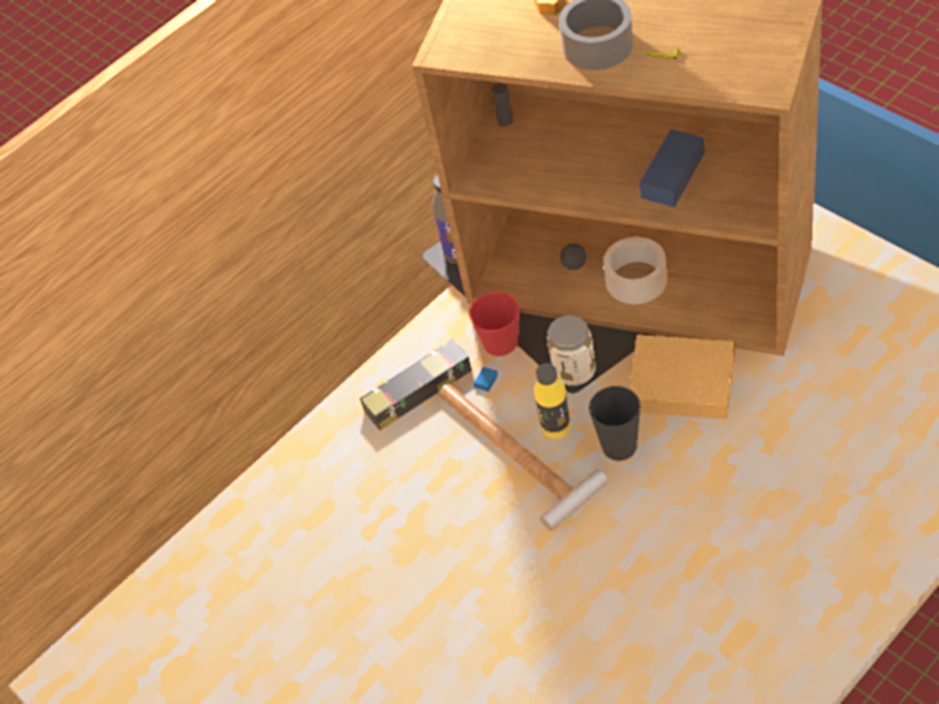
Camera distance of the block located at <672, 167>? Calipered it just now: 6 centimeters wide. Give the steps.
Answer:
True size = 6.0 cm (from the question)
Opposite edges: (654, 158), (690, 178)
Size in the image = sqrt((690 - 654)^2 + (178 - 158)^2) = 41 px
Focal length: about 1570 px
Depth = focal length * true size / size in the image = 1570 * 6.0 / 41 = 229.8 cm
